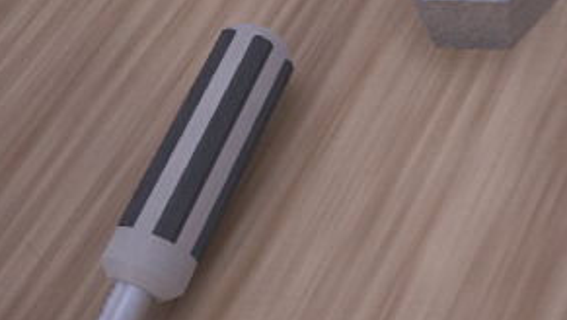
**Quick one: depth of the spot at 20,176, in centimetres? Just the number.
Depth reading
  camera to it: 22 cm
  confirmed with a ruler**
22

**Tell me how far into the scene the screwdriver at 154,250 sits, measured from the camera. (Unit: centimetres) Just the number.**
16.9

